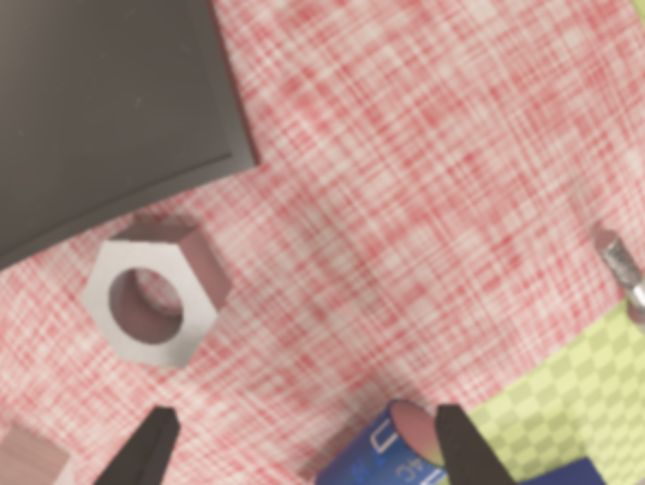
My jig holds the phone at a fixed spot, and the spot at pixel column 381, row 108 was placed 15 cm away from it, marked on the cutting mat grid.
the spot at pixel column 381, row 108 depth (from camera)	15 cm.
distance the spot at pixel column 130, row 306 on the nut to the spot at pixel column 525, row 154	18 cm.
